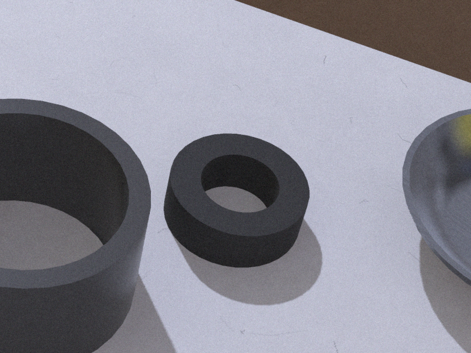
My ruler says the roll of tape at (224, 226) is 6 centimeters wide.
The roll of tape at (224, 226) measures 6 centimeters across.
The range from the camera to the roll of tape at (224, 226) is 54 centimeters.
